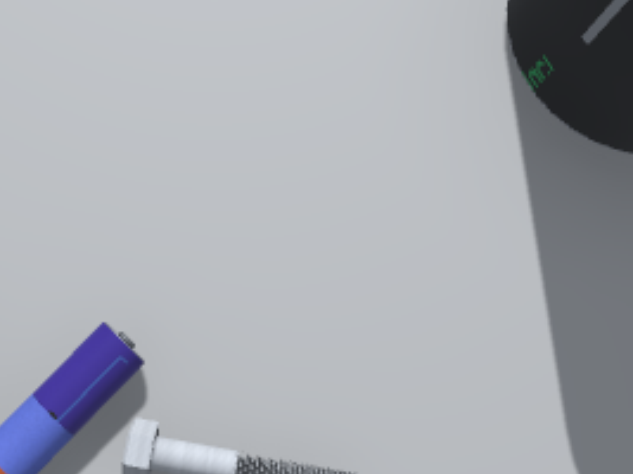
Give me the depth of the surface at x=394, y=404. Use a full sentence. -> The distance from the camera to the surface at x=394, y=404 is 0.246 m.
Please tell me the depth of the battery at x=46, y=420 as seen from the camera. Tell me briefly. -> The battery at x=46, y=420 is at a depth of 0.225 m.
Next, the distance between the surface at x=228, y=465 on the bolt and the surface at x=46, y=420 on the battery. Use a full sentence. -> The surface at x=228, y=465 on the bolt and the surface at x=46, y=420 on the battery are 0.044 m apart.
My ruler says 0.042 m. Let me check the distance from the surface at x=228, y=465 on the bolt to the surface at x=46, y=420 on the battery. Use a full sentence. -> Going straight from the surface at x=228, y=465 on the bolt to the surface at x=46, y=420 on the battery covers 0.042 m.
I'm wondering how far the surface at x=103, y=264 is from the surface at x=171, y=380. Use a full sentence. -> Going straight from the surface at x=171, y=380 to the surface at x=103, y=264 covers 0.033 m.
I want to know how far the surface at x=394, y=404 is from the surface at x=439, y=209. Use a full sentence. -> As the crow flies, the surface at x=394, y=404 to the surface at x=439, y=209 is 0.049 m.
